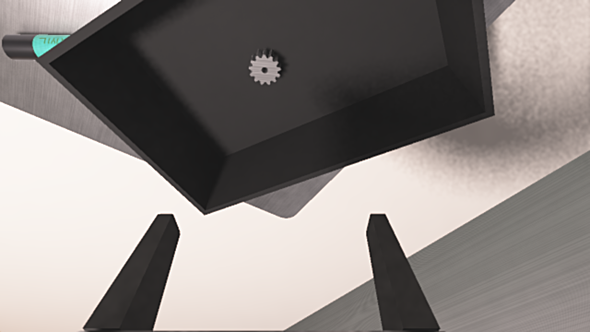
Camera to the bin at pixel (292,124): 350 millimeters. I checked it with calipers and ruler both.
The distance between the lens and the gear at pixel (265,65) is 288 millimeters.
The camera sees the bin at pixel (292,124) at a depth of 350 millimeters.
